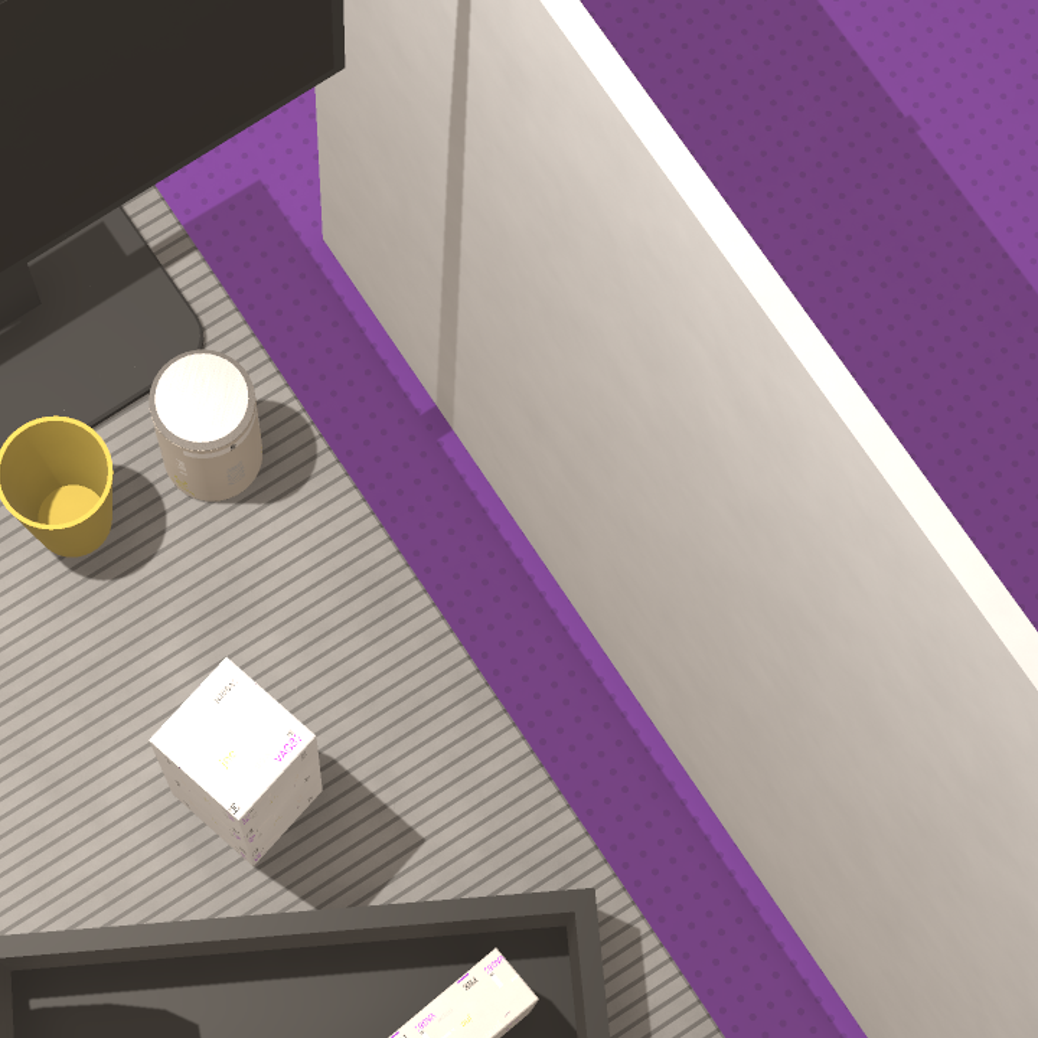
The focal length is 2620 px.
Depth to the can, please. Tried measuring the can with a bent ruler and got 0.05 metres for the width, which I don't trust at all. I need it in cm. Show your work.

True span ≈ 6.3 cm
Opposite edges: (158, 437), (257, 412)
Span in pixels = √((257 - 158)² + (437 - 412)²) = 102 px
Distance from the camera = focal length · true span / span in pixels = 2620 · 6.3 / 102 = 161.8 cm
